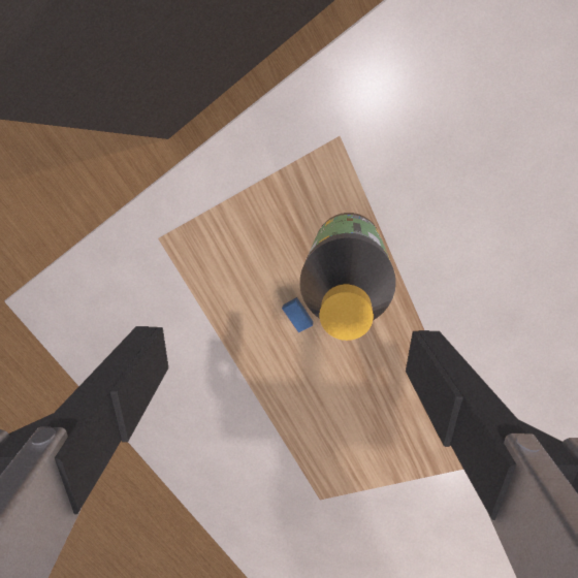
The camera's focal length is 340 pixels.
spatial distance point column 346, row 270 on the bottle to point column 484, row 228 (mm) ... 199
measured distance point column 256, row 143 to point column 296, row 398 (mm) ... 306
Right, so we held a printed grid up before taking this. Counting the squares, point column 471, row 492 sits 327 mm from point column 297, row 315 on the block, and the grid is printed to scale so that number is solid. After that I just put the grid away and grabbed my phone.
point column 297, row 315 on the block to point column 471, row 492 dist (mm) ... 327
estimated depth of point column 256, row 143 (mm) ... 325
